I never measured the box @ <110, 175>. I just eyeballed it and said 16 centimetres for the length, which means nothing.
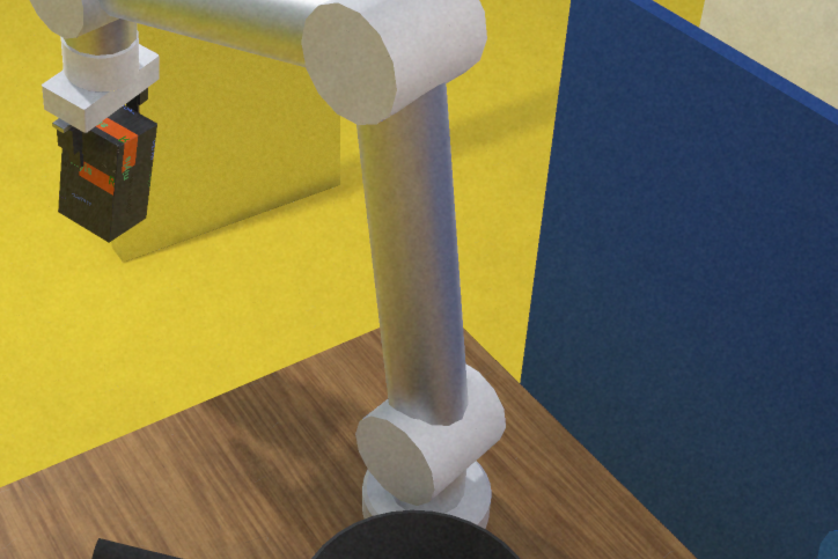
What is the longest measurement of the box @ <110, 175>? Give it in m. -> 0.14
